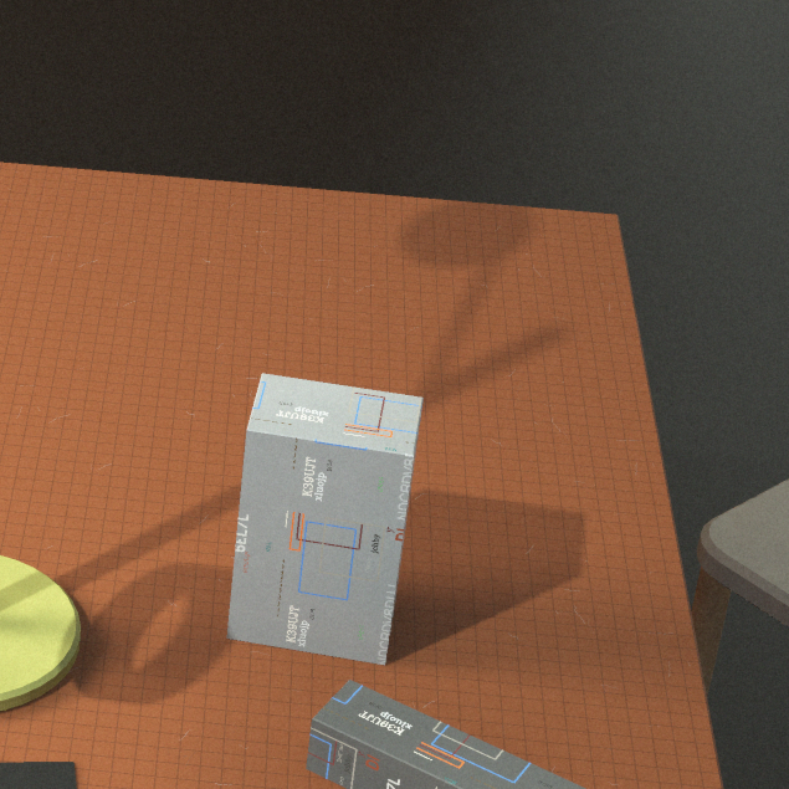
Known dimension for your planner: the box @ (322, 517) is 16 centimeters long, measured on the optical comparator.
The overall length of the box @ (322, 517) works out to 16 centimeters.
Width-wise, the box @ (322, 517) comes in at 9 centimeters.
